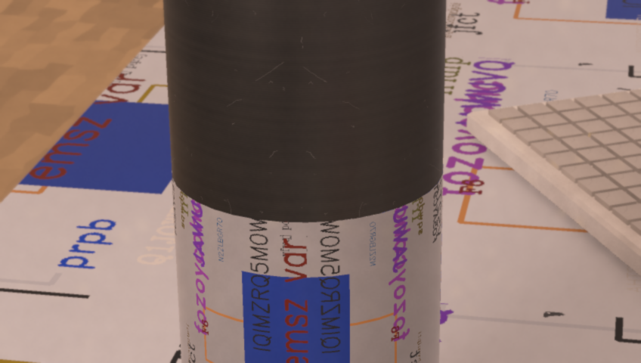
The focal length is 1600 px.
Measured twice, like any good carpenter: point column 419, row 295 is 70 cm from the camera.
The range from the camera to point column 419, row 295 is 70 cm.
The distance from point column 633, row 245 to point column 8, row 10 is 378 cm.
